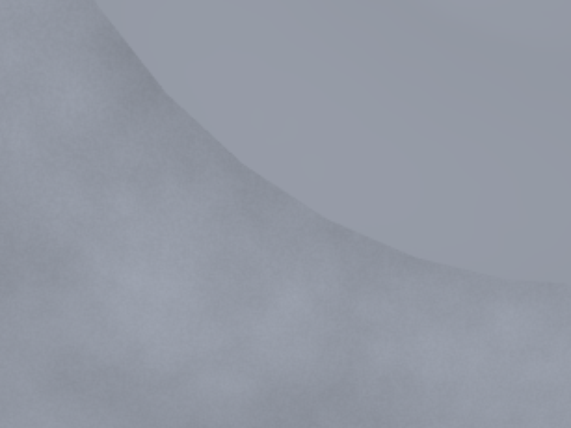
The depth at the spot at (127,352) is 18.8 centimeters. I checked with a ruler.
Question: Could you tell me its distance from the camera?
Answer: 18.8 centimeters

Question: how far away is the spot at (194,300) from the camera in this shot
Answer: 18.2 centimeters

